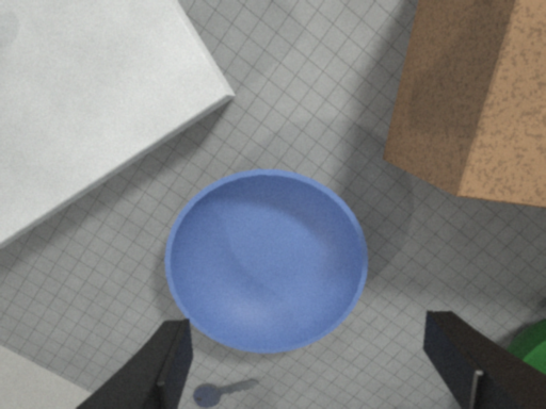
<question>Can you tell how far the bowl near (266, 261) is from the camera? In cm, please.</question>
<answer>21.9</answer>
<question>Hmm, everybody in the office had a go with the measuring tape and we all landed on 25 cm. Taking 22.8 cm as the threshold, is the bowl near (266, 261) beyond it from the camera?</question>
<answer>Yes</answer>
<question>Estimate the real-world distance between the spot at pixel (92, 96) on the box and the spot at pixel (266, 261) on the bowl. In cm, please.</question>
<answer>15</answer>
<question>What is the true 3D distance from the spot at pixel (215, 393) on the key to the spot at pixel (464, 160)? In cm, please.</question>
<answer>26.1</answer>
